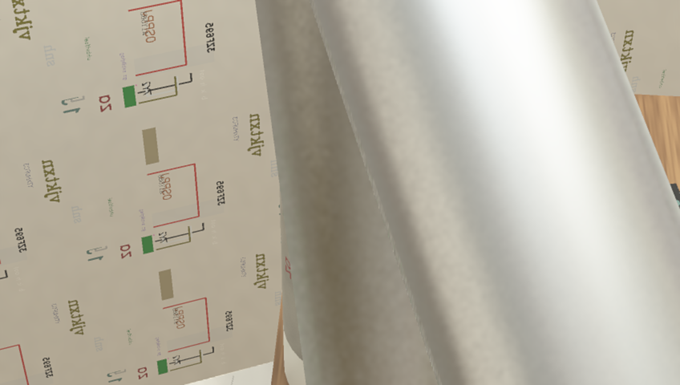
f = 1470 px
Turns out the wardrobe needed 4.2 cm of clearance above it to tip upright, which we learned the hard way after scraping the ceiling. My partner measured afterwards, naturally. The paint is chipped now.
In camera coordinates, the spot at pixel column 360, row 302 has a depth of 52.3 cm.
